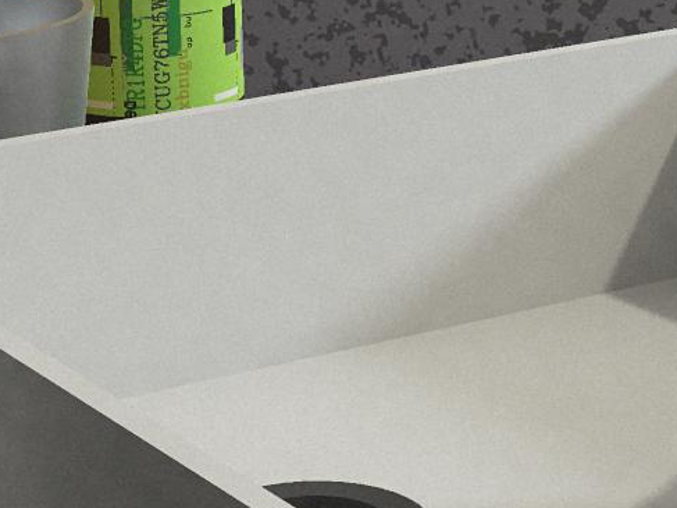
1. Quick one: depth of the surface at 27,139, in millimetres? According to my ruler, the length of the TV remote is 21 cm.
Approx. 643 mm
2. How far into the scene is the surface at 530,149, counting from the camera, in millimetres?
Approx. 726 mm
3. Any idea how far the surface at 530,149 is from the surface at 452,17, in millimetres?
Approx. 529 mm
